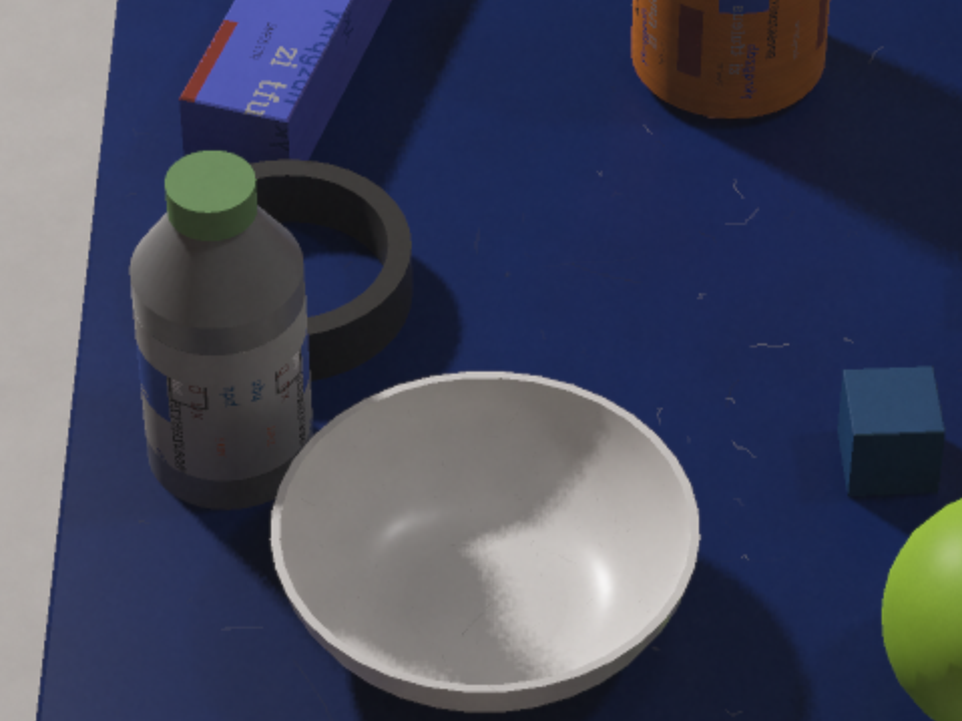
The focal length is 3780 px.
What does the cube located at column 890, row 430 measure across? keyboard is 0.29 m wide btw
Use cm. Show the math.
Depth ≈ 130.1 cm
Endpoints: (838, 433), (942, 429)
Span in pixels = √((942 - 838)² + (433 - 429)²) = 104 px
True span = depth × span in pixels / focal length = 130.1 × 104 / 3780 = 3.6 cm
